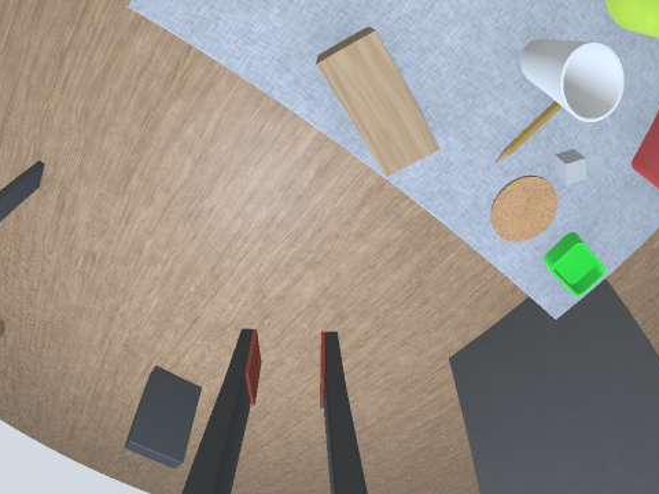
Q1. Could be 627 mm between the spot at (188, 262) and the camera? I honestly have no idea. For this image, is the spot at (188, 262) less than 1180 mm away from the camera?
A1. No.

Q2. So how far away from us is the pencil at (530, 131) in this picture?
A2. 362 mm.

